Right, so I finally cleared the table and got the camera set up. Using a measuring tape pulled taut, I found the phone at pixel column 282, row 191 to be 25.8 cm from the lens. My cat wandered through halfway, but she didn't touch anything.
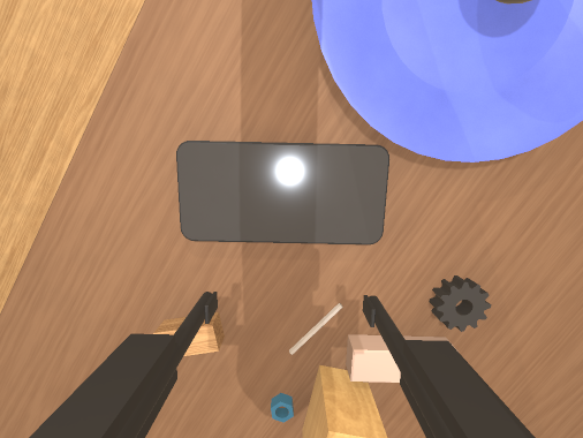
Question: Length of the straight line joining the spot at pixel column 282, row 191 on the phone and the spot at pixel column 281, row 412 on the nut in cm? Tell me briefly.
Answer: Straight line: 25.3 cm.

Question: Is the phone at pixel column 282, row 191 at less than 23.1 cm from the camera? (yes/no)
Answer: No.

